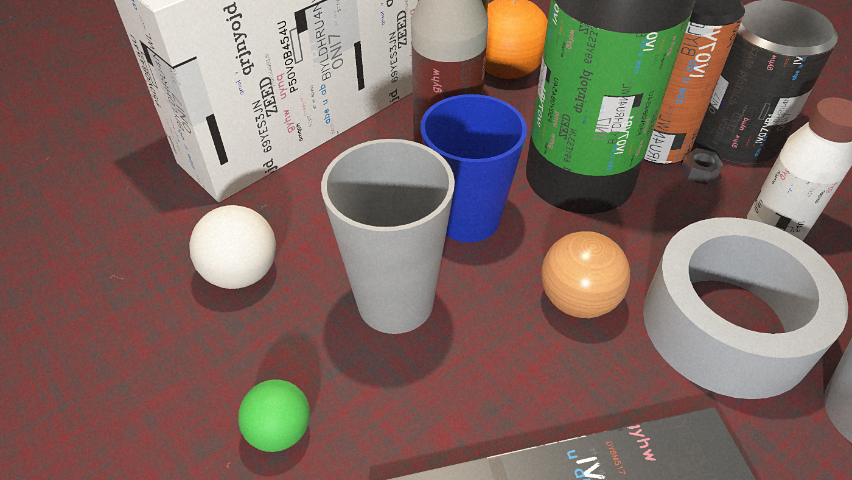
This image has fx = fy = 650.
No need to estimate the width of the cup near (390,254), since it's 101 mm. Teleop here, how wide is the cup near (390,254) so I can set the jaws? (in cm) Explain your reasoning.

Physical span = 10.1 cm, as given
No estimate is needed, so the answer is 10.1 cm.
